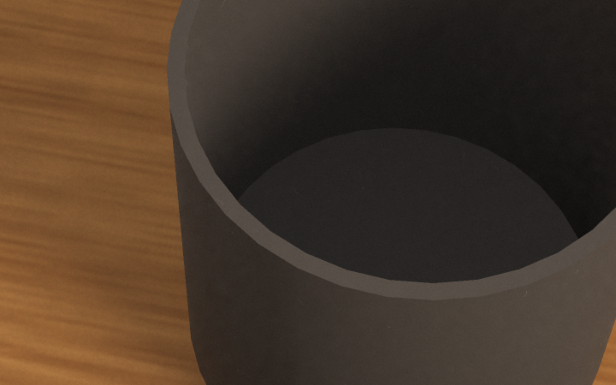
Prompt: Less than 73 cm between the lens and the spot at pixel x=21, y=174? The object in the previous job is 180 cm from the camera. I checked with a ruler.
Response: yep

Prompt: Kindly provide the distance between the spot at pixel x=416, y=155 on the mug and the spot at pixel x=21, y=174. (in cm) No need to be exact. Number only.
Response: 8

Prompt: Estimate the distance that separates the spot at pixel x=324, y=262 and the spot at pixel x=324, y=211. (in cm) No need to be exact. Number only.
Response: 11

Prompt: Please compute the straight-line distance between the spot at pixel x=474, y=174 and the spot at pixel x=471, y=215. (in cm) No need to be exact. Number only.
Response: 1

